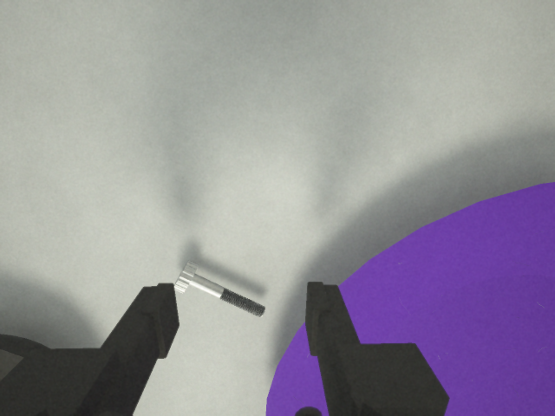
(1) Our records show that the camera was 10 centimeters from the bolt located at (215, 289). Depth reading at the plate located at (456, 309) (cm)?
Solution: 11.4 centimeters.
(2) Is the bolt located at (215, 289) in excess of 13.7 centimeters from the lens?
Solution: No
